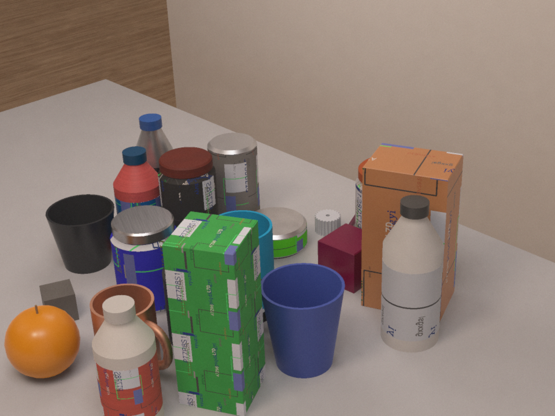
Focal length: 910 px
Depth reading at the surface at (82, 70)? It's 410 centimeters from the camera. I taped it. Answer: 410 centimeters
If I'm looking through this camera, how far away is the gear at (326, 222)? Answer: 120.6 centimeters
